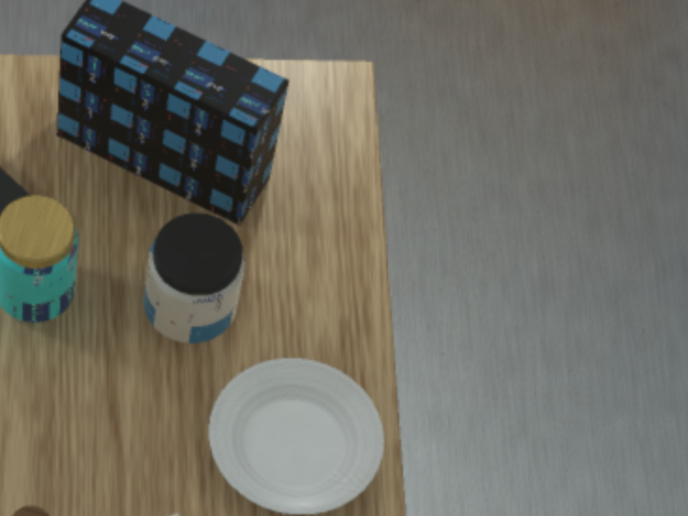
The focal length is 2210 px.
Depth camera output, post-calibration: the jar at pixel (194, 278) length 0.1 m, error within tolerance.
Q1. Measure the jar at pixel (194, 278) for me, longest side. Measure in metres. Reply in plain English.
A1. Using the given value, 0.1 m.

